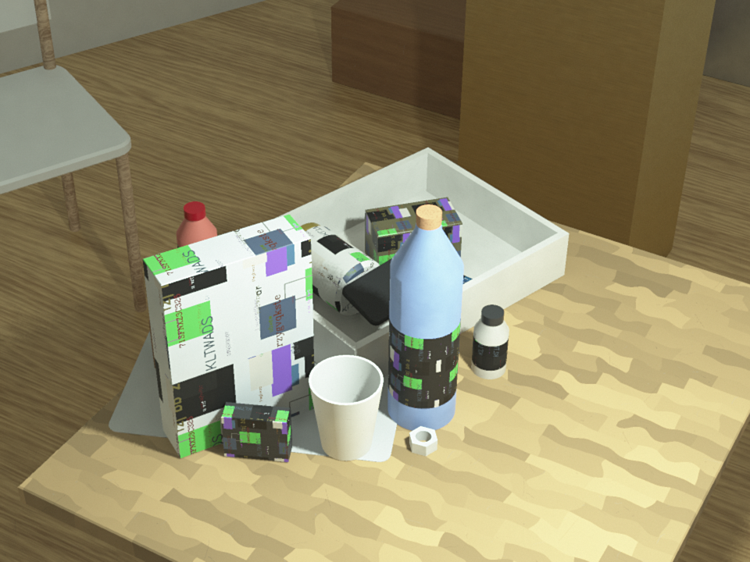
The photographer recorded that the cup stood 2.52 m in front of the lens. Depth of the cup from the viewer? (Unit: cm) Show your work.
Depth = 252.0 cm (your figure)
Answer: 252.0 cm
